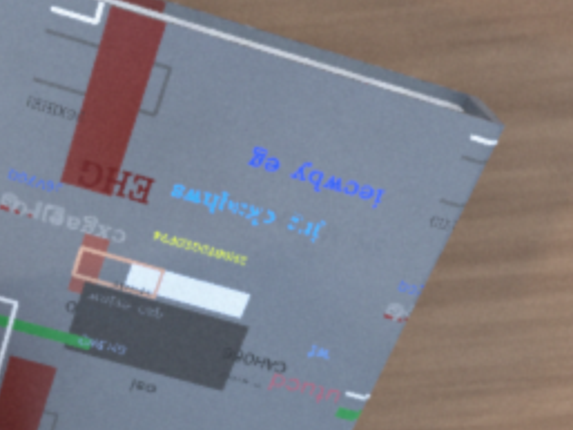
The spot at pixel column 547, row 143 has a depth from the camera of 16.7 cm.
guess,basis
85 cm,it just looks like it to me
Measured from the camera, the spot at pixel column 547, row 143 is 16.7 cm away.
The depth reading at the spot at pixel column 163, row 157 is 14.4 cm.
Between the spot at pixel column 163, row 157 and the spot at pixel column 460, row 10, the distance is 5.2 cm.
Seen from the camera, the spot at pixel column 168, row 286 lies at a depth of 15.3 cm.
